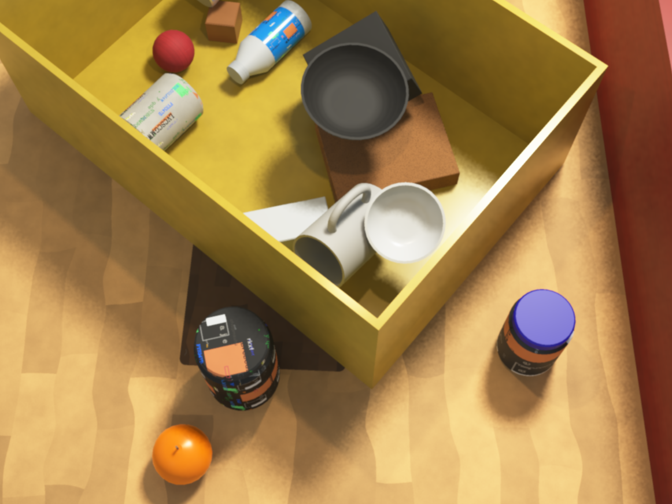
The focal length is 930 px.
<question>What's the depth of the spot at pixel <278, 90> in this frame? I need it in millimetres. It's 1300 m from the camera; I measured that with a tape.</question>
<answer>1300 m can't be right. It looks like about 1267 mm.</answer>
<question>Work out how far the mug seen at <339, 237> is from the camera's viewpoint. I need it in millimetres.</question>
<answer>Roughly 1047 mm</answer>
